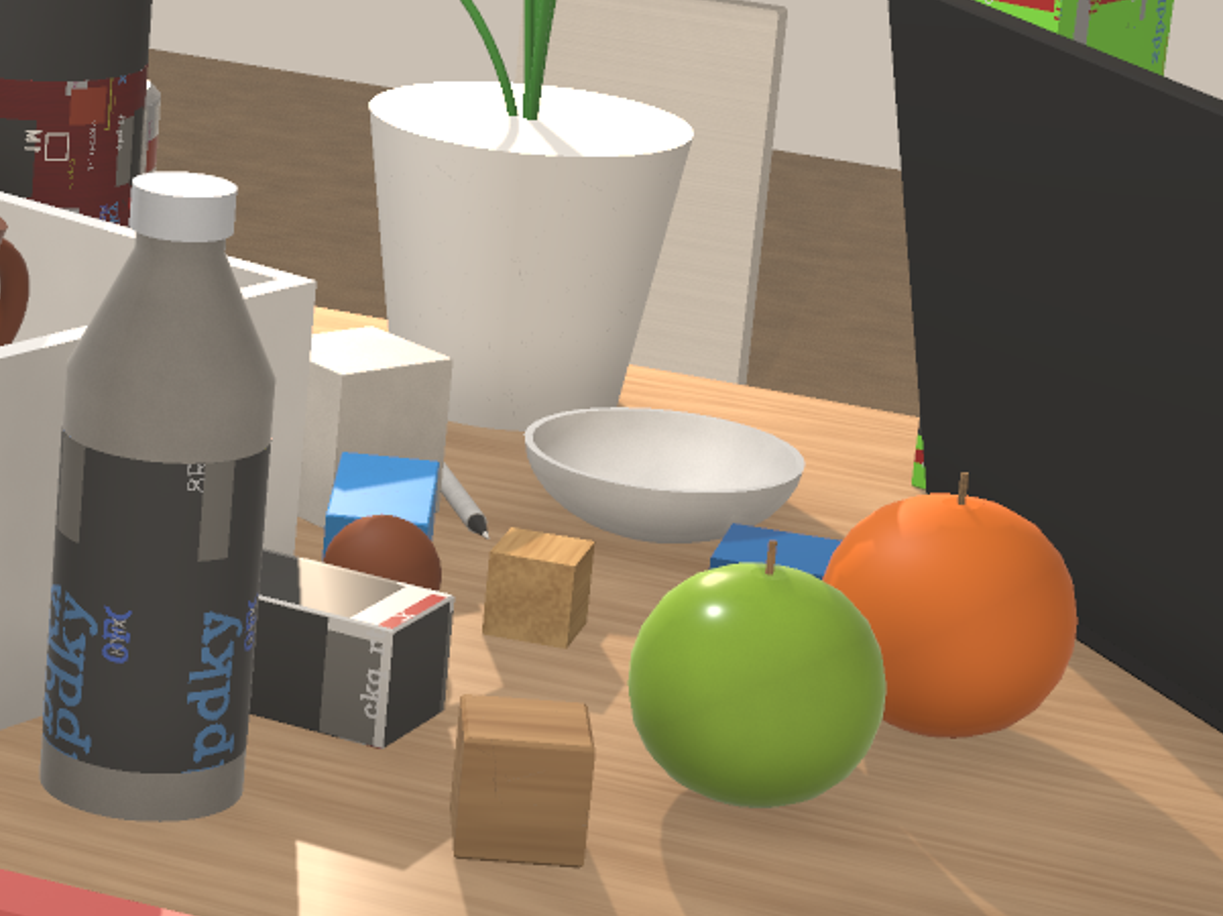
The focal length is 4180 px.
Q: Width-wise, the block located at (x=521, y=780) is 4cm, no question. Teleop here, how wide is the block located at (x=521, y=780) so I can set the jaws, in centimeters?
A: 4
